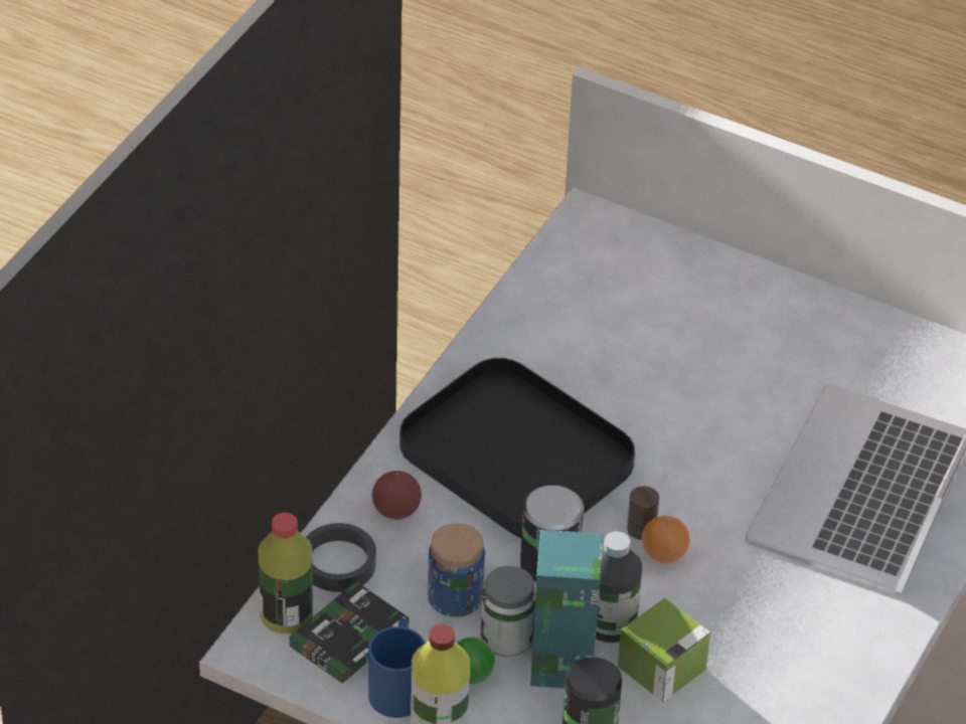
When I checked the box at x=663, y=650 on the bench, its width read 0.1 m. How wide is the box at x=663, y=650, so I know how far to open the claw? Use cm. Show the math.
True size = 10.0 cm (your figure)
Answer: 10.0 cm
